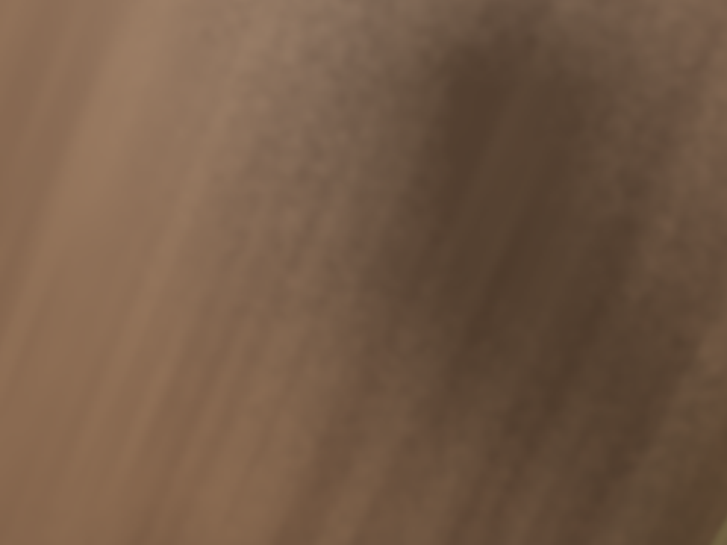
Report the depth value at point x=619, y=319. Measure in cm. 12.7 cm
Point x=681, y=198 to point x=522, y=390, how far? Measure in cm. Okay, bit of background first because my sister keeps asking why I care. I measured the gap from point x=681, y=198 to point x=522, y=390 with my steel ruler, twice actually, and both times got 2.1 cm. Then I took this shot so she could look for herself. 2.1 cm
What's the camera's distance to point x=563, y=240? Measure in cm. 11.7 cm
